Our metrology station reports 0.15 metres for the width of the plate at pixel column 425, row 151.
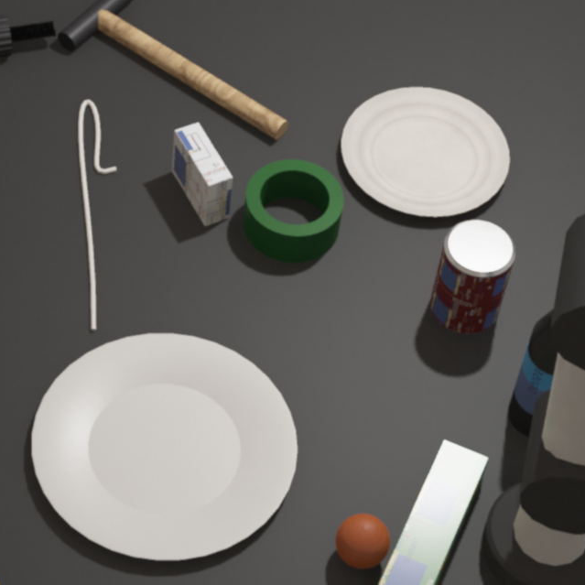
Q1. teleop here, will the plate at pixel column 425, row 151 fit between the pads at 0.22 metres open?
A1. Yes

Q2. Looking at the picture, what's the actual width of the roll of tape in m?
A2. ~0.08 metres

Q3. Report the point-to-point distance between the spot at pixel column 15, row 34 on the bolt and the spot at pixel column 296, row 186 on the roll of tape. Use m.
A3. ~0.3 metres

